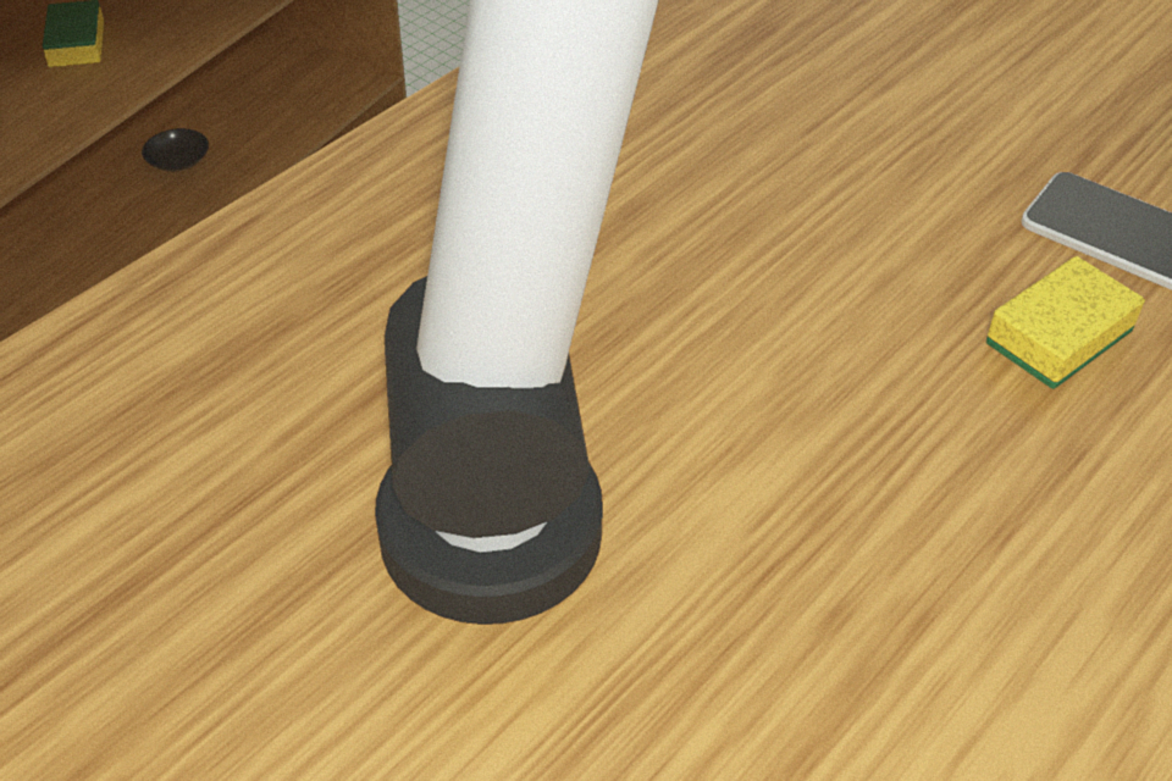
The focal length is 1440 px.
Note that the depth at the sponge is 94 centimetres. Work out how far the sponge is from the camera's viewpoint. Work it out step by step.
Distance from the camera ≈ 94.0 cm (as stated)
There's nothing to calculate: the depth is 94.0 cm.
